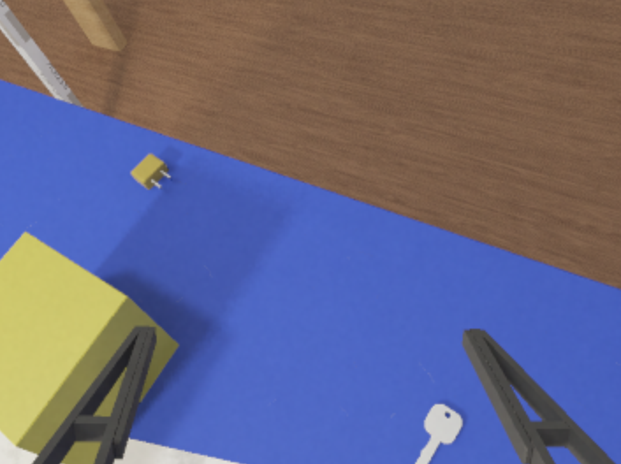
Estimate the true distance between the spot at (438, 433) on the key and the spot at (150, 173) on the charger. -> approx. 32.9 centimetres
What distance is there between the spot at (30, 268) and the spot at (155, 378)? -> approx. 12.8 centimetres
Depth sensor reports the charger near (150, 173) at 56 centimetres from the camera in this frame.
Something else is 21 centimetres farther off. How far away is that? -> 77 centimetres
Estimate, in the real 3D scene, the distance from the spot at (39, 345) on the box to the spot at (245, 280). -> approx. 16.8 centimetres
